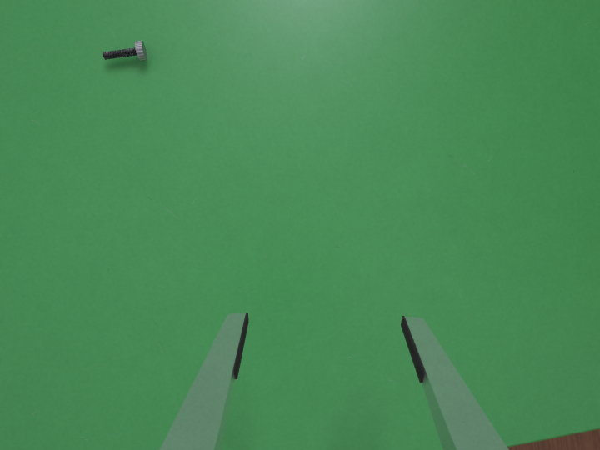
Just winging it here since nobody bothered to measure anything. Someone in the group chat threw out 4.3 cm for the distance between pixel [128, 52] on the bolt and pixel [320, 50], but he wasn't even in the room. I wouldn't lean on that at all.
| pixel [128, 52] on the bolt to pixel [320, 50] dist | 10 cm |
